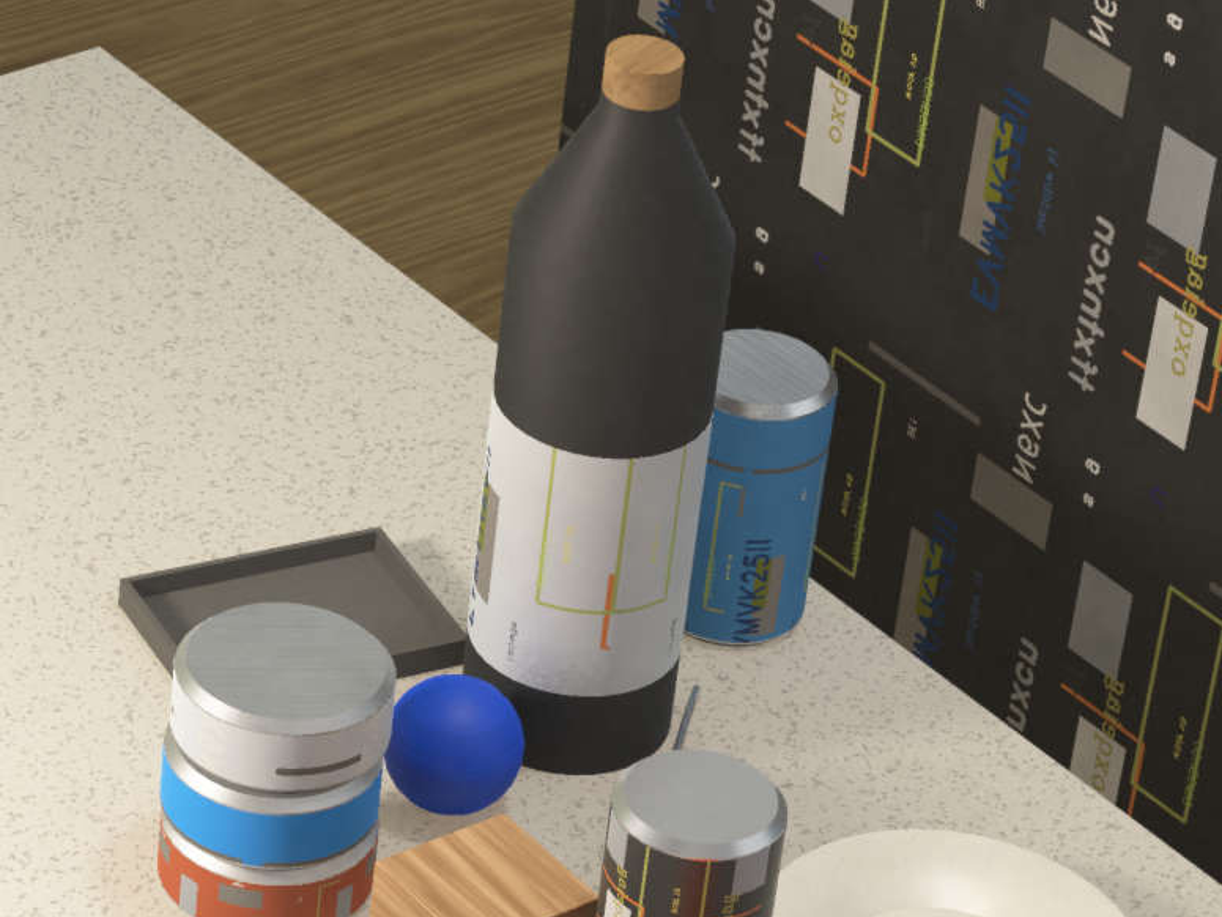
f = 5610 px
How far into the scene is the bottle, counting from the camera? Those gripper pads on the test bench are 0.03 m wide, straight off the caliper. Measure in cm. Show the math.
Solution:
True size ≈ 8.7 cm
Edges: (493, 392), (712, 417)
Apparent size = √((712 − 493)² + (417 − 392)²) = 220 px
Depth = focal length × true size / apparent size = 5610 × 8.7 / 220 = 221.8 cm
